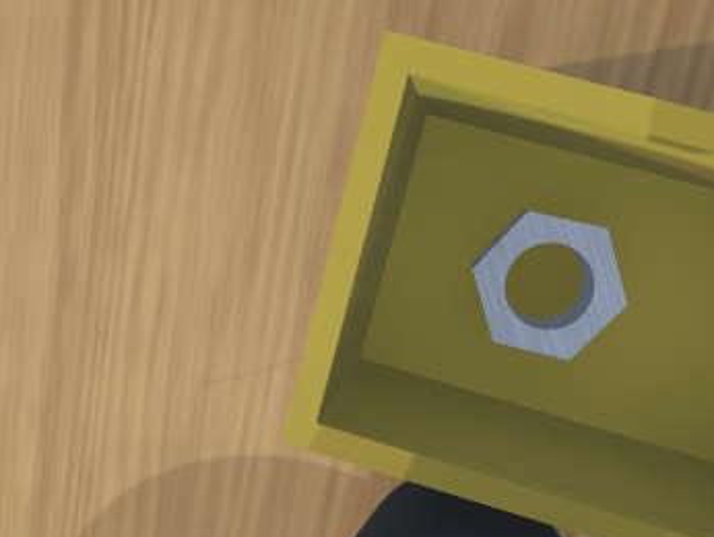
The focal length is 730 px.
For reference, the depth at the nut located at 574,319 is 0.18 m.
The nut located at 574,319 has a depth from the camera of 0.18 m.
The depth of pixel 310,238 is 0.21 m.
